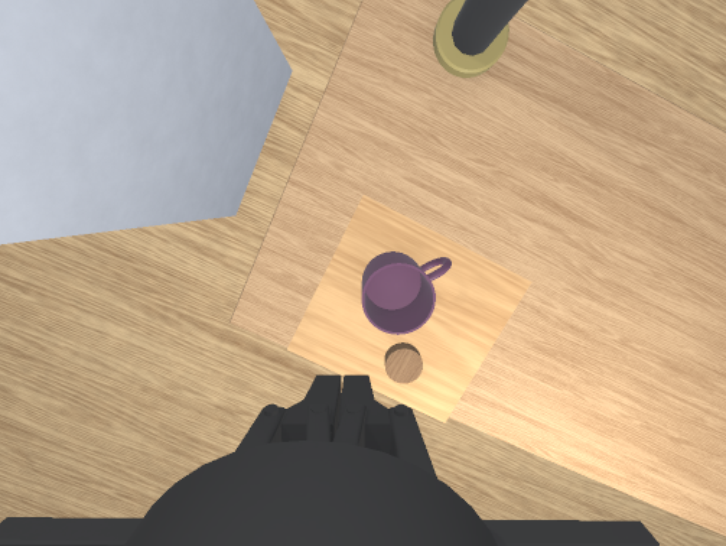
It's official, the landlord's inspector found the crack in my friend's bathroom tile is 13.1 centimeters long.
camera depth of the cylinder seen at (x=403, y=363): 51.7 centimeters
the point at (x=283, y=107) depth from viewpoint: 127.3 centimeters
